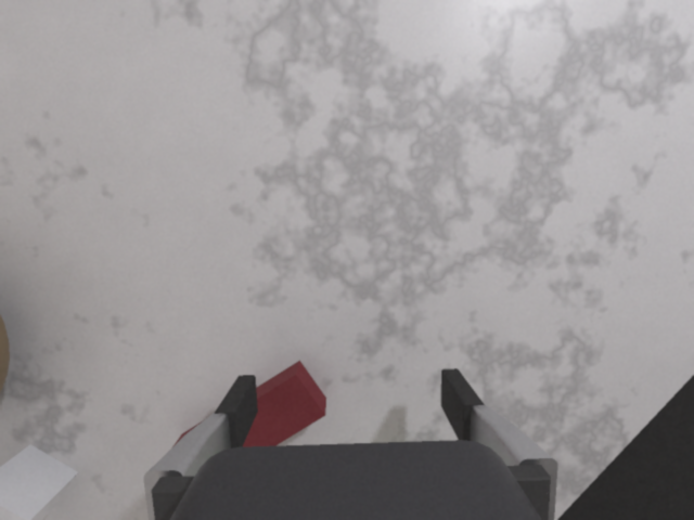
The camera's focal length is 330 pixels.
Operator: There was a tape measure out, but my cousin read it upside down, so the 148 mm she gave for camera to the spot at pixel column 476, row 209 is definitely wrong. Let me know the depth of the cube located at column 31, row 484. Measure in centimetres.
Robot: 18.7
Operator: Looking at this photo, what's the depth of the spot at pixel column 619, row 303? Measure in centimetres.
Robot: 20.1
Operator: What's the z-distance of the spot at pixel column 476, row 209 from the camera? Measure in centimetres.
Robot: 19
